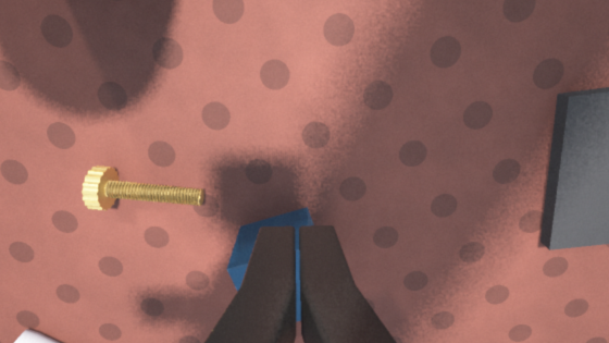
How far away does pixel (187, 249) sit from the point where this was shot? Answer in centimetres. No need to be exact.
18 centimetres

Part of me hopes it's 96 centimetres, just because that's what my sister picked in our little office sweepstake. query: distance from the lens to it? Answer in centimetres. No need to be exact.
18 centimetres

